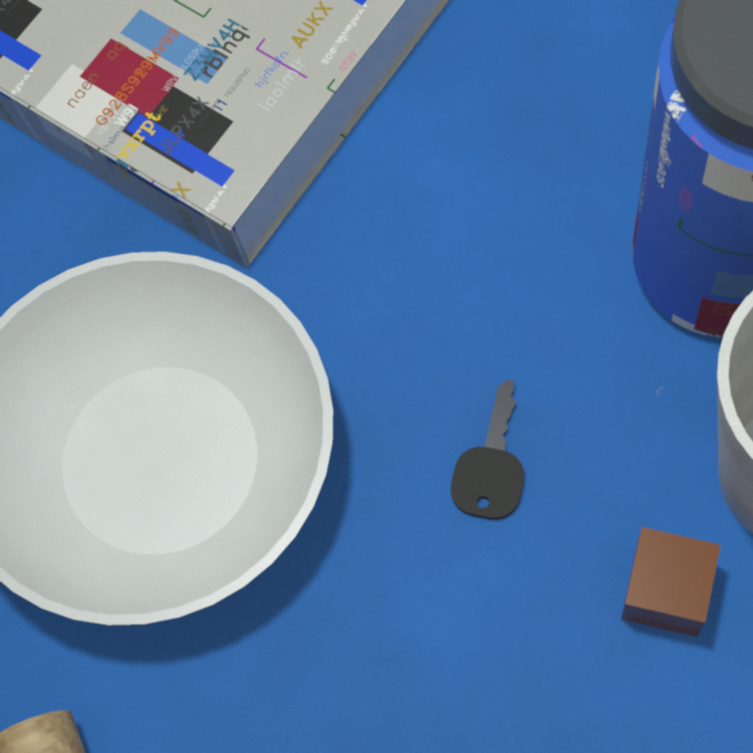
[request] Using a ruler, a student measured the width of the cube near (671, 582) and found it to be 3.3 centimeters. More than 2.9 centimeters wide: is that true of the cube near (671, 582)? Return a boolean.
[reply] True
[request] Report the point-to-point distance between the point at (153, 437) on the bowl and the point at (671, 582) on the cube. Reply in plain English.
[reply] The segment joining the point at (153, 437) on the bowl and the point at (671, 582) on the cube has a length of 23.5 centimeters.
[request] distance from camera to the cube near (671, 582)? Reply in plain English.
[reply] Seen from the camera, the cube near (671, 582) lies at a depth of 64.4 centimeters.
